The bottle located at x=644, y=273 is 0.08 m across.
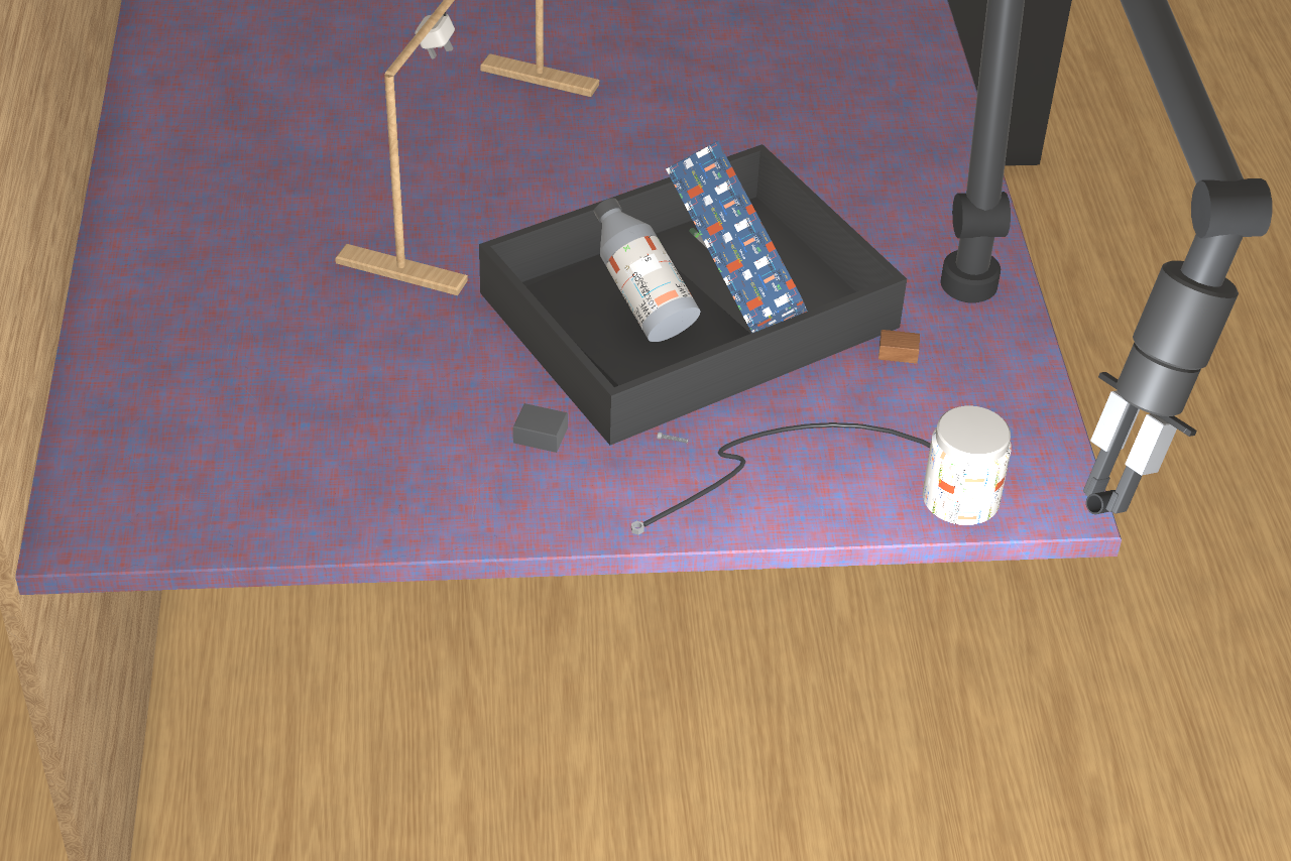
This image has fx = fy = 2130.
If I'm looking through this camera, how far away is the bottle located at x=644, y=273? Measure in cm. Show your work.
Real size = 8.0 cm (as stated)
Edge pixels: (615, 282), (666, 252)
Size in pixels = √((666 - 615)² + (282 - 252)²) = 59 px
Depth = focal length × real size / size in pixels = 2130 × 8.0 / 59 = 288.8 cm
